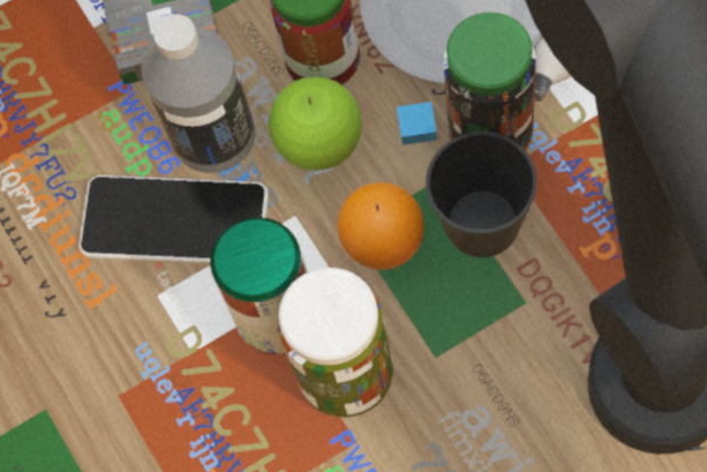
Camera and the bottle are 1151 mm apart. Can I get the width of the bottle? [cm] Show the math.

Depth = 115.1 cm (from the question)
Edges: (156, 109), (238, 76)
Apparent size = sqrt((238 - 156)^2 + (109 - 76)^2) = 88 px
Focal length ≈ 1580 px
Physical size = depth * apparent size / focal length = 115.1 * 88 / 1580 = 6.4 cm
